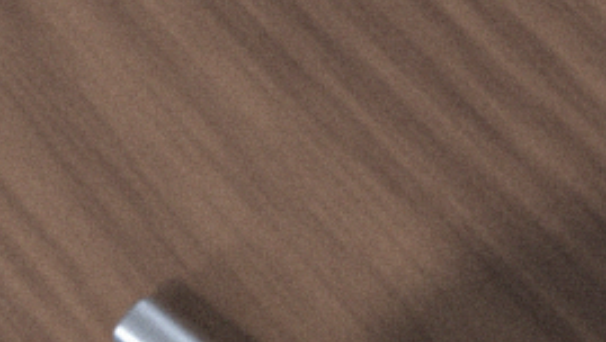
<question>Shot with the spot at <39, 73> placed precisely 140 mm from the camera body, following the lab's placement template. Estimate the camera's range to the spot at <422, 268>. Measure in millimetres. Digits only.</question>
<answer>126</answer>
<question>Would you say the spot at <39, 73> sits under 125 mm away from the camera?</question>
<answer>no</answer>
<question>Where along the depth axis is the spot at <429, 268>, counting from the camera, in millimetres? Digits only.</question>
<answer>126</answer>
